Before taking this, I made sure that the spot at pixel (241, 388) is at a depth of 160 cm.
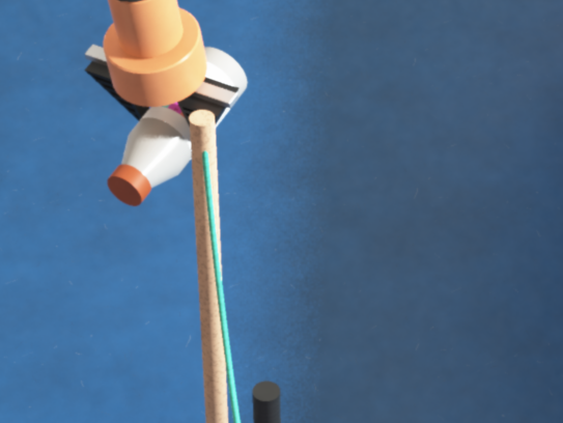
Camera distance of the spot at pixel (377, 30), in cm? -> about 193.4 cm
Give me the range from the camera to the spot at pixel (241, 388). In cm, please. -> 160 cm
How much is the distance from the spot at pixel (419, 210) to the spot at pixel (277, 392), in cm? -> about 71.3 cm
